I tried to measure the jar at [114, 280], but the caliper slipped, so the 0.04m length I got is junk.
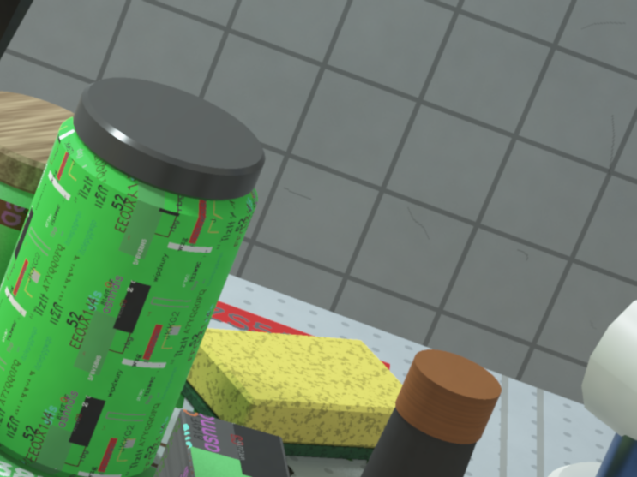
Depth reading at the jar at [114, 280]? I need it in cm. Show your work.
Actual span ≈ 16.7 cm
Opposite edges: (37, 468), (187, 93)
Span in the image = sqrt((187 - 37)^2 + (468 - 93)^2) = 404 px
Focal length ≈ 3840 px
Depth = focal length * actual span / span in the image = 3840 * 16.7 / 404 = 158.7 cm
